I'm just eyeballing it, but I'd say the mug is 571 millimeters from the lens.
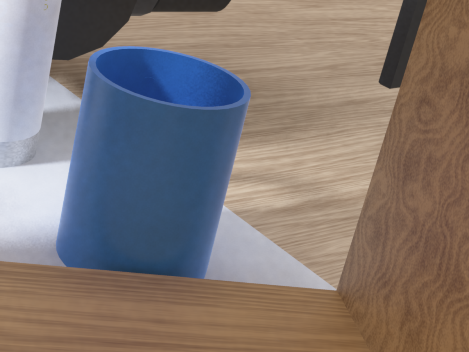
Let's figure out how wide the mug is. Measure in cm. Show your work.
Depth ≈ 44.3 cm
Edges: (72, 150), (229, 178)
Size in the image = sqrt((229 - 72)^2 + (178 - 150)^2) = 159 px
Focal length ≈ 1010 px
Physical size = depth * size in the image / focal length = 44.3 * 159 / 1010 = 7.0 cm
